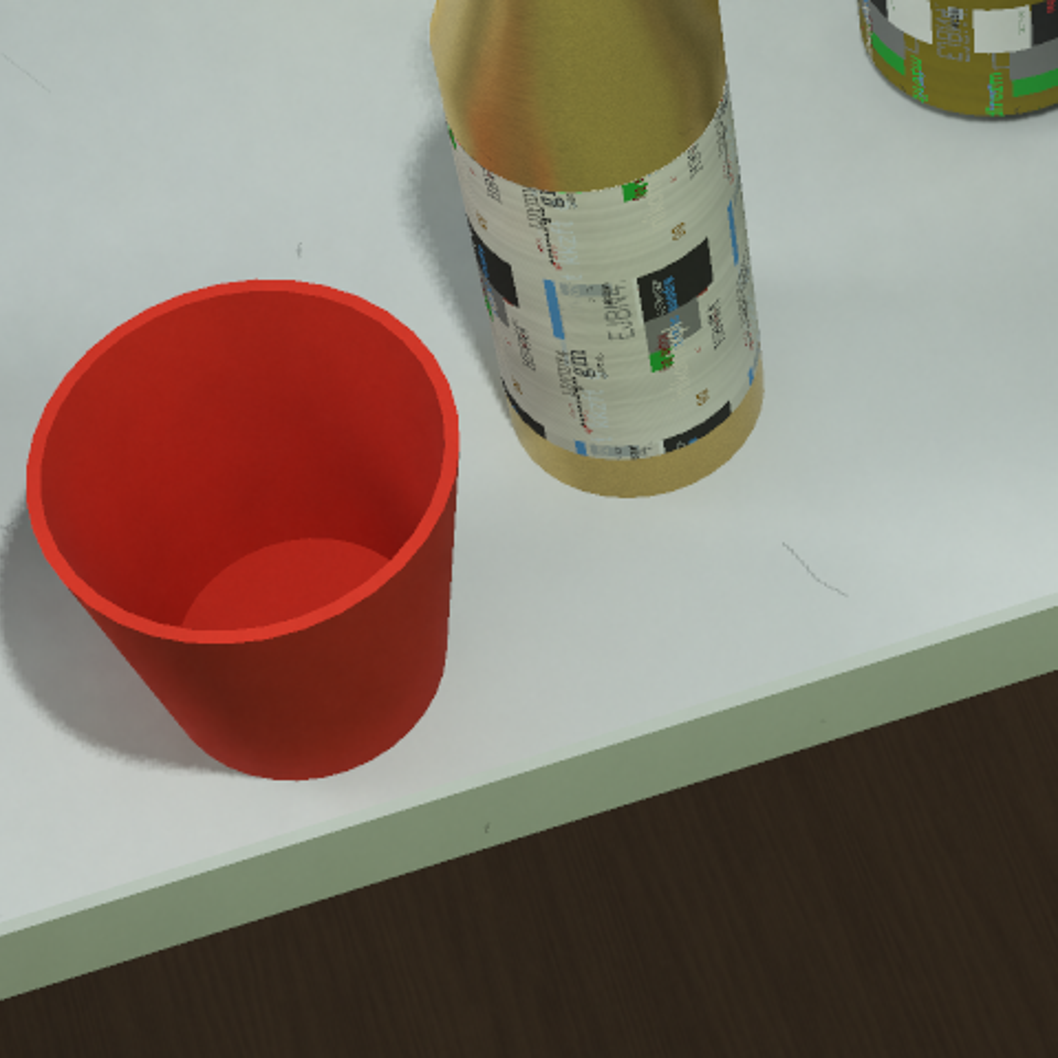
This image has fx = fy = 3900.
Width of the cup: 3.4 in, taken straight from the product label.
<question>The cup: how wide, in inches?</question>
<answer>No need to estimate: it's 3.4 in.</answer>
